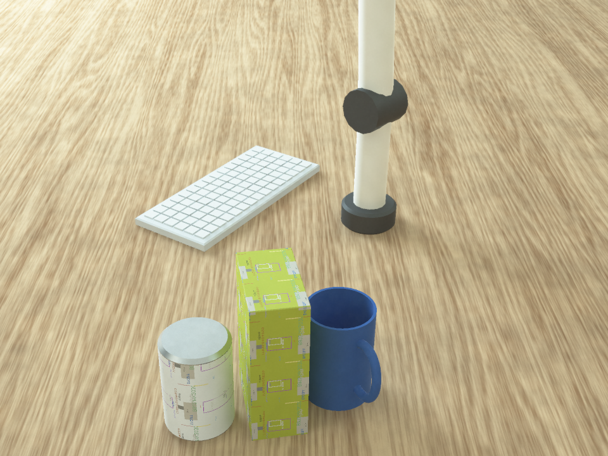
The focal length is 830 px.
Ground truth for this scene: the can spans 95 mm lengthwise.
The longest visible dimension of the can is 95 mm.
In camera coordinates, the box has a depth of 599 mm.
